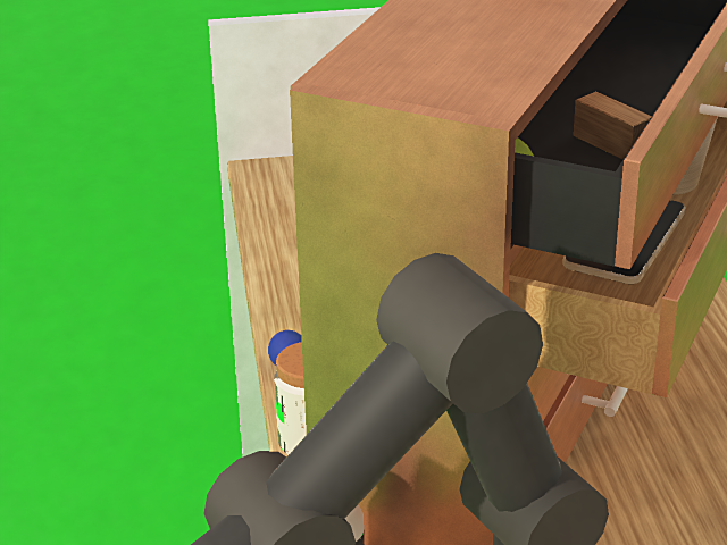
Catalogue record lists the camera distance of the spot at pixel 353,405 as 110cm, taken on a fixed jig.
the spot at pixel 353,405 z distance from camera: 110cm
